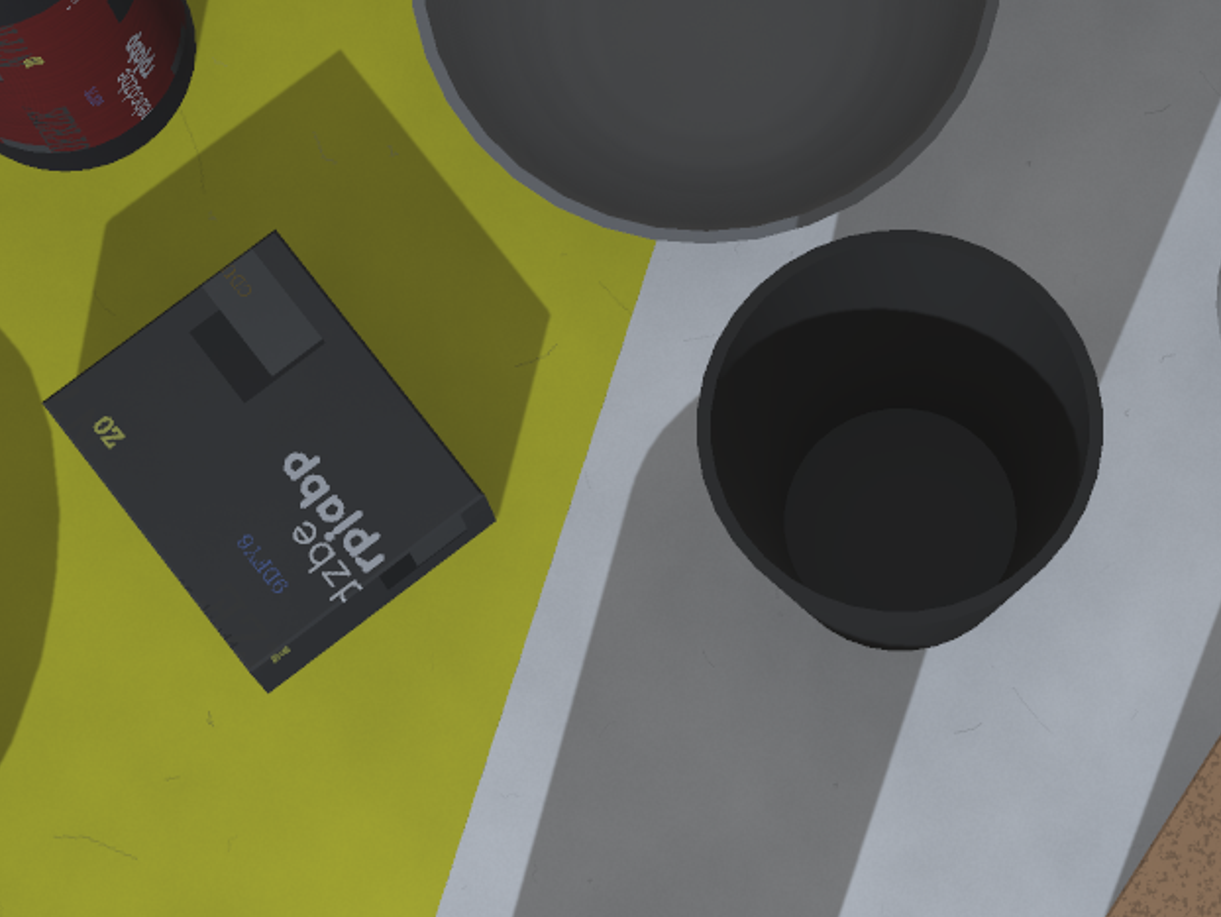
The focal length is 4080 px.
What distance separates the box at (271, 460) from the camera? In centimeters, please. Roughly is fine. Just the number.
94
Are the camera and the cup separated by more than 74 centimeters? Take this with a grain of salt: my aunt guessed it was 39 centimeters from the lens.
yes
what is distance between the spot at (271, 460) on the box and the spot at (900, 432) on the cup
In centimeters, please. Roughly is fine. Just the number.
15
